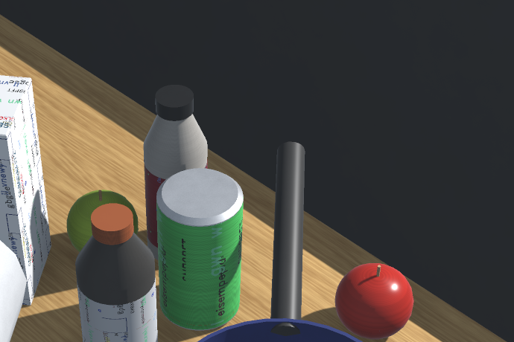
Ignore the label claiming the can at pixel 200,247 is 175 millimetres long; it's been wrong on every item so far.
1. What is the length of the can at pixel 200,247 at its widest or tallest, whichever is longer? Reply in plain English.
The longest visible dimension of the can at pixel 200,247 is 132 millimetres.
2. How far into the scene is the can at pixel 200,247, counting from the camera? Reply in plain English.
The can at pixel 200,247 has a depth from the camera of 905 millimetres.
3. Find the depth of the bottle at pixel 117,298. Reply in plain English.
The distance between the lens and the bottle at pixel 117,298 is 870 millimetres.
